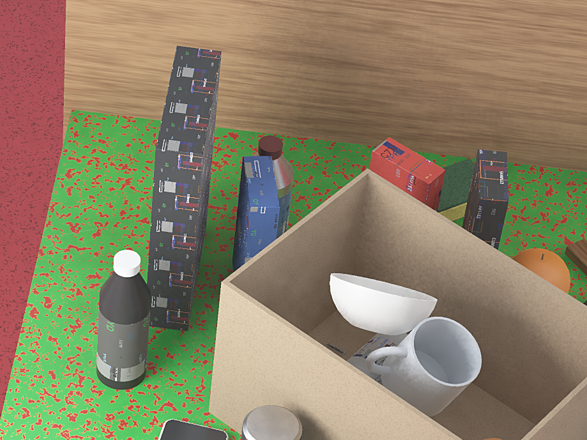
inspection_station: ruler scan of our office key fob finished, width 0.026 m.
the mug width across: 0.11 m
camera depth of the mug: 2.5 m
